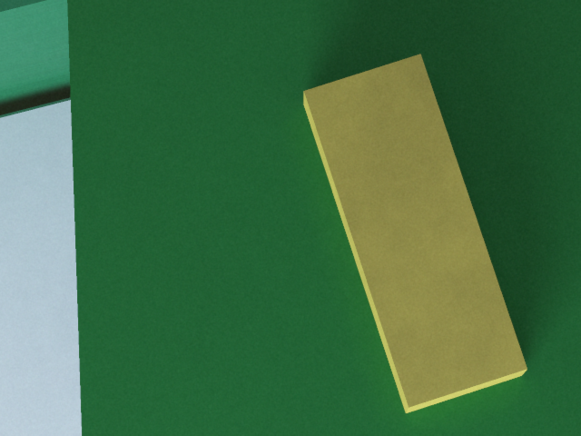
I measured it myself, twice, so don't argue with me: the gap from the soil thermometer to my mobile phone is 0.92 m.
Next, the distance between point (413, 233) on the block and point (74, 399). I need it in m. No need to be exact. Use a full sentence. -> Between point (413, 233) on the block and point (74, 399), the distance is 0.55 m.
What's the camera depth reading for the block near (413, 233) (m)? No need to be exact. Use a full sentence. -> The distance from the camera to the block near (413, 233) is 1.15 m.
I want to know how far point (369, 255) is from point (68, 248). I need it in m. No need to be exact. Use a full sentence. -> The straight-line distance between point (369, 255) and point (68, 248) is 0.55 m.
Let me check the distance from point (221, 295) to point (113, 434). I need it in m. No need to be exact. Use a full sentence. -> Taking depth into account, point (221, 295) and point (113, 434) are 0.08 m apart.
